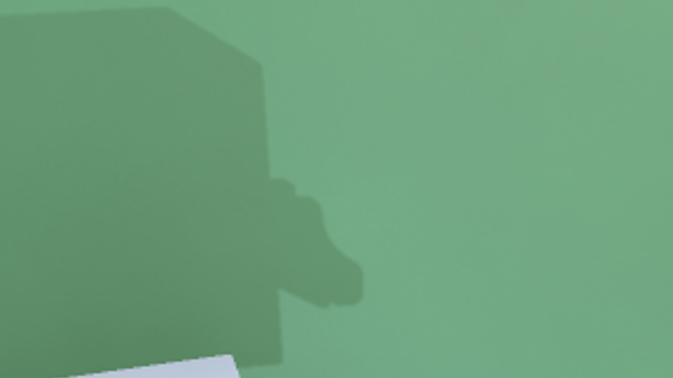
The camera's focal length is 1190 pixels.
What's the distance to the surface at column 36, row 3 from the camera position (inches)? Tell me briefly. Close to 6.6 inches.
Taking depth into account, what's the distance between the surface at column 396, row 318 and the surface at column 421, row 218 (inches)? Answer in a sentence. It's about 0.7 inches.
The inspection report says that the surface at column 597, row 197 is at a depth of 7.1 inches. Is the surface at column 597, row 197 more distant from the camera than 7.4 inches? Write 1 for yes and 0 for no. 0
